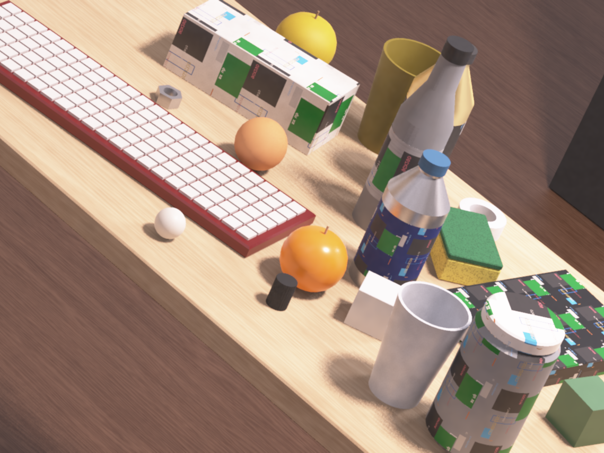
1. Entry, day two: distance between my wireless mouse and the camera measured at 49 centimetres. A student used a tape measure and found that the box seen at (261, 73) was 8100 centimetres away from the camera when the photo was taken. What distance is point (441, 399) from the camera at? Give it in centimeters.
281 centimetres
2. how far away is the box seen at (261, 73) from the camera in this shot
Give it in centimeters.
I think there's been a mix-up: it looks like 319 centimetres, not 8100 centimetres.
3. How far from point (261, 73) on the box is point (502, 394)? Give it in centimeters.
58 centimetres
